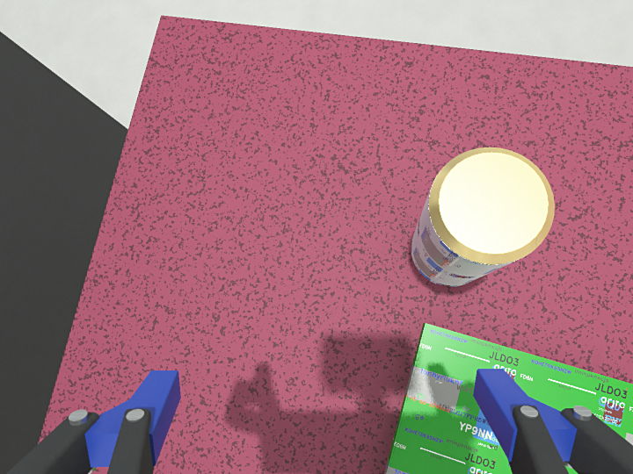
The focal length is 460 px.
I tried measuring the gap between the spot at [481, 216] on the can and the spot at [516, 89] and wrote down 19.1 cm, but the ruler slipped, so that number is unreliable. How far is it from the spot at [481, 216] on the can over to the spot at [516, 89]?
19.3 cm

